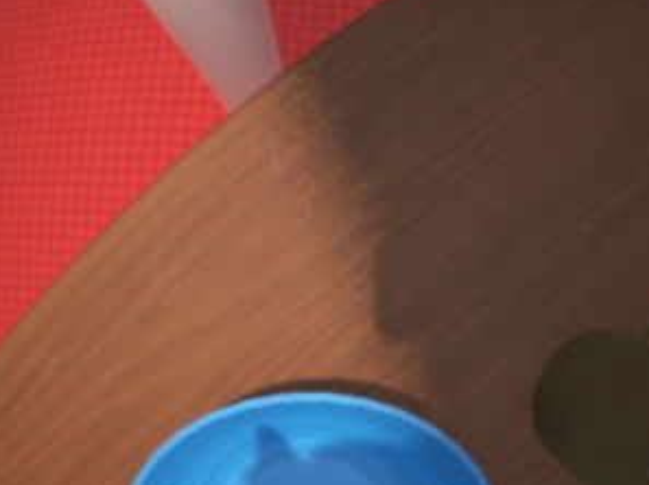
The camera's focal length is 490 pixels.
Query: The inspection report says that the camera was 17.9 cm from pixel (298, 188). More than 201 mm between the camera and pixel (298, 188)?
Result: no
